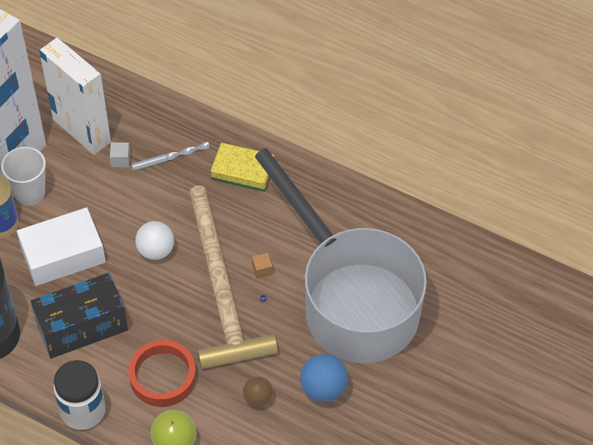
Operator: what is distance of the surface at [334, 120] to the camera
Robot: 10.9 ft
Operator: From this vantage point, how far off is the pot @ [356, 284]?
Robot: 7.6 ft
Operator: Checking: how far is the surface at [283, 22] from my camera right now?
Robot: 11.4 ft
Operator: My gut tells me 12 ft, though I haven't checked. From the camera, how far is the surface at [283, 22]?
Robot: 11.4 ft
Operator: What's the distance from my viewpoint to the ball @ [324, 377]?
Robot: 7.1 ft
